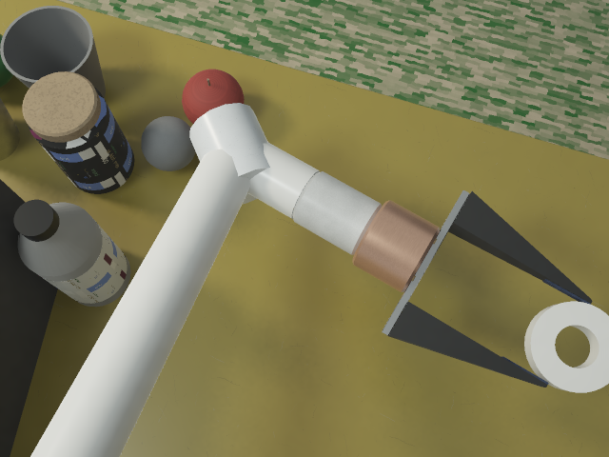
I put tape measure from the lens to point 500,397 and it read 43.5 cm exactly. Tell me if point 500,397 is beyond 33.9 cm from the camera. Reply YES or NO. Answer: YES
